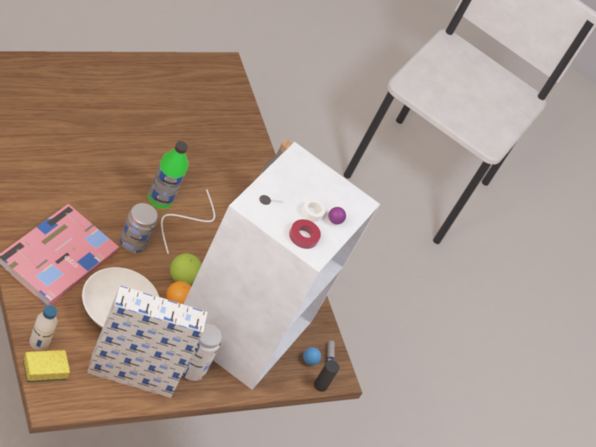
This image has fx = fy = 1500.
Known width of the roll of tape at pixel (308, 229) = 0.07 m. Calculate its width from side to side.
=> 0.07 m.
